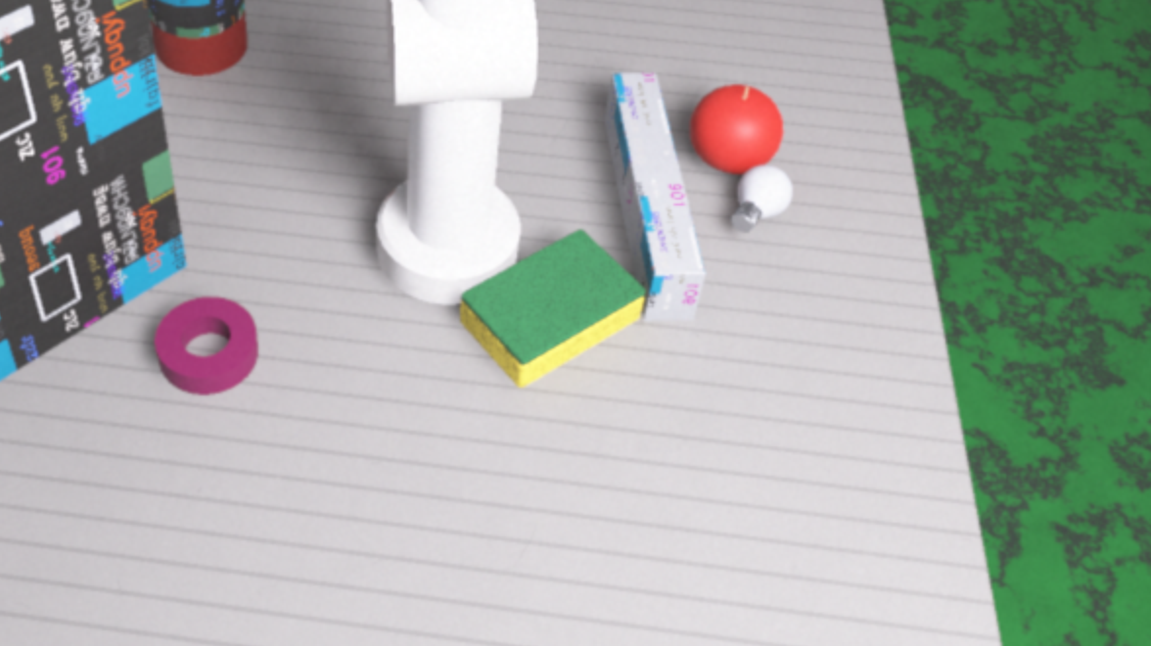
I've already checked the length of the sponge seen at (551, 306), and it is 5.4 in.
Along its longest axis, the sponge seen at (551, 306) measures 5.4 in.
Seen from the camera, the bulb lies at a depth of 46.3 in.
